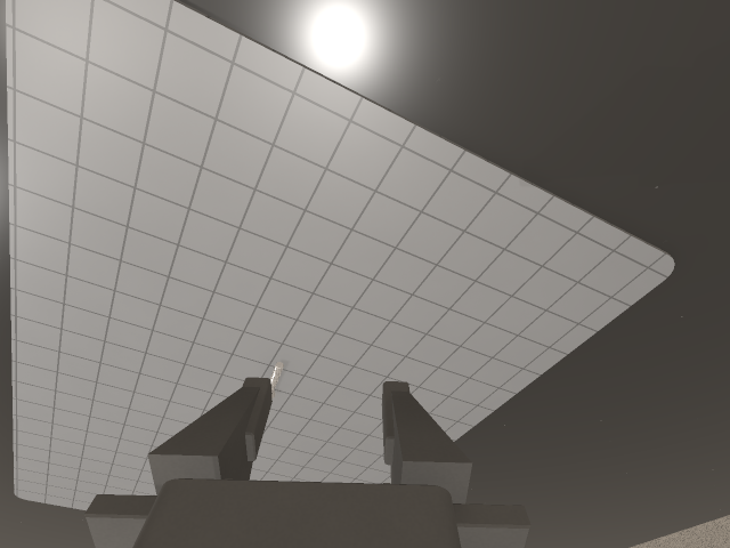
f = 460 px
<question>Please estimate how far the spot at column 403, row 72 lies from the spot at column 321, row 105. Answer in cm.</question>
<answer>It's about 3.9 centimetres.</answer>
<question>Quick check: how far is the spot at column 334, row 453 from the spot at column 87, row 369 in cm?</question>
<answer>I'd say 22.1 centimetres.</answer>
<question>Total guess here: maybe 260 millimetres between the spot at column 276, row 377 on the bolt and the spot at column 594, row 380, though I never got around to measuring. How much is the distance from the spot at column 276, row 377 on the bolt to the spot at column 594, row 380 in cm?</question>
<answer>They're about 24.2 centimetres apart.</answer>
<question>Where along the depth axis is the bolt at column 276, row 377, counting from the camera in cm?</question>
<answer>Approximately 33.4 centimetres.</answer>
